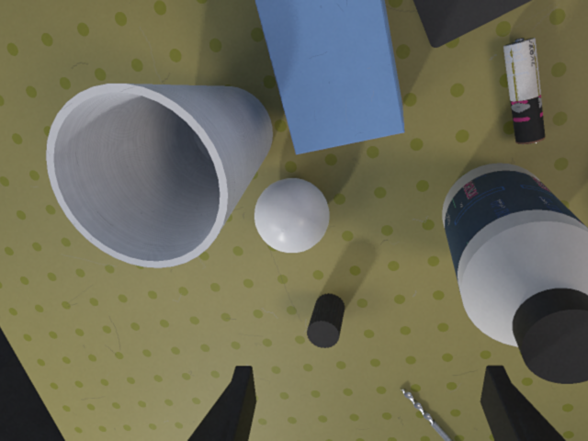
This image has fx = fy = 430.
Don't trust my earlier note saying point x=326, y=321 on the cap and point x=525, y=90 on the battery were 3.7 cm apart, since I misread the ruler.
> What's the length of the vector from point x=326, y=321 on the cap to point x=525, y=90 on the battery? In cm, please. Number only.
16.6
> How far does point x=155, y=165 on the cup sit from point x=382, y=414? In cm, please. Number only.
23.9
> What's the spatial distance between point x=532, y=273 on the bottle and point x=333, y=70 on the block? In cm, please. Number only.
10.5
